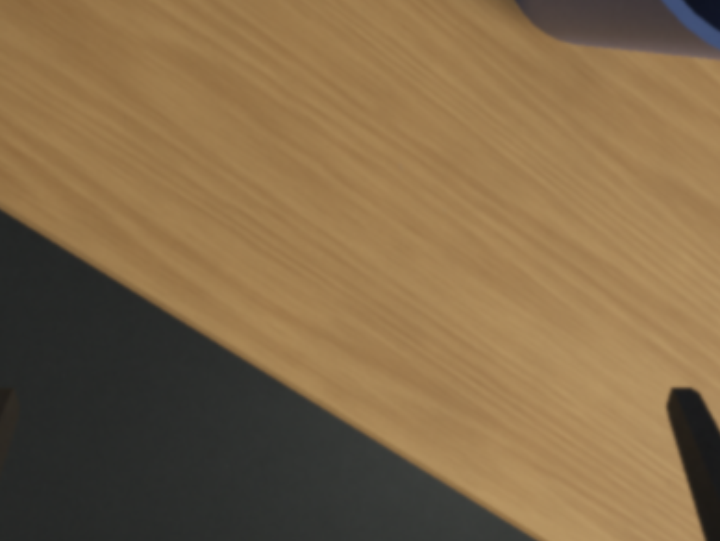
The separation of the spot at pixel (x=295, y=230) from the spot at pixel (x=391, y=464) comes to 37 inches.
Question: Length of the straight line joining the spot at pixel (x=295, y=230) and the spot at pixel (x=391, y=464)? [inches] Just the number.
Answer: 37

